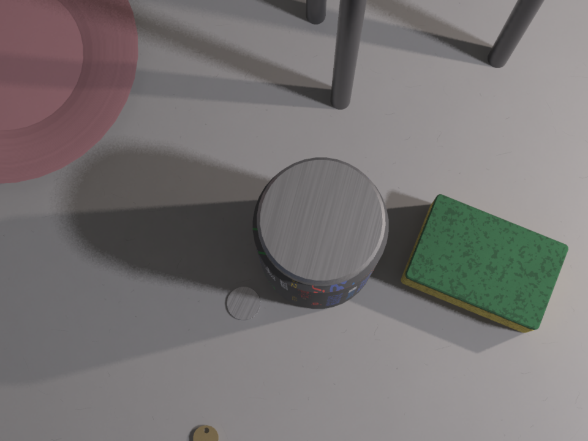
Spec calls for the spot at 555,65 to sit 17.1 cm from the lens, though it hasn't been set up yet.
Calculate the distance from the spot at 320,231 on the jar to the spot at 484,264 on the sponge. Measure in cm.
15.9

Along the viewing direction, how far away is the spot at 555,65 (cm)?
81.4

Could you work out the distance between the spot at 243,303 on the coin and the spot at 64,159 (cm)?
17

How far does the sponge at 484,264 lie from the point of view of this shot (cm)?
75

